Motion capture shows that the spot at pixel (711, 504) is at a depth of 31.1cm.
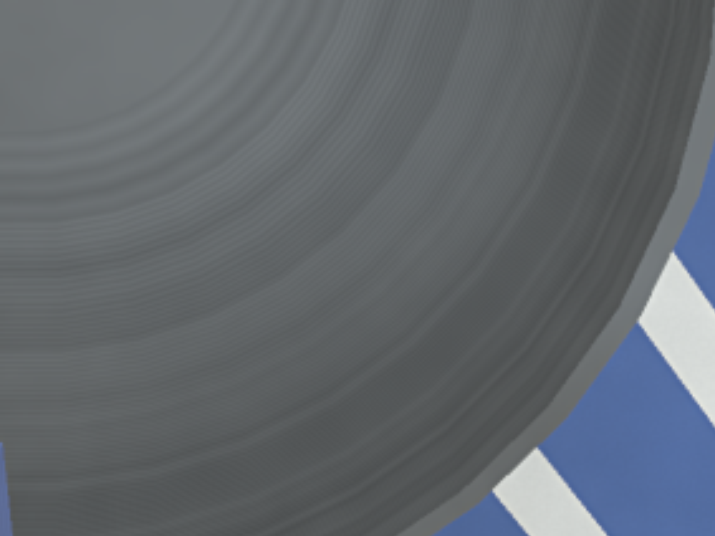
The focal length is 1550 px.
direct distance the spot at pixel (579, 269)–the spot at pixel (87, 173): 9.6cm
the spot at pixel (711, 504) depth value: 31.1cm
